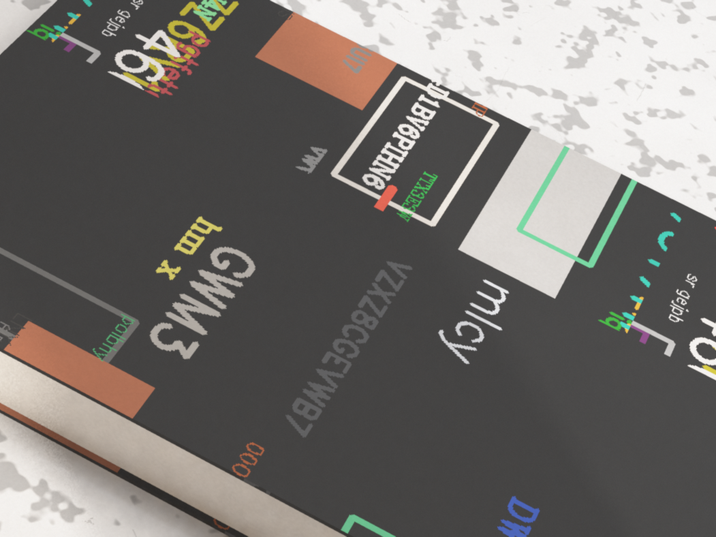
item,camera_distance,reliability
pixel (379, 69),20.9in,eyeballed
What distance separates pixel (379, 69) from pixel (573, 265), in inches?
2.8
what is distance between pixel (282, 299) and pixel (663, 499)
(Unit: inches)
3.5
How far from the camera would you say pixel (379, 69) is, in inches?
17.8
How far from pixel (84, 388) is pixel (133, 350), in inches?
0.6
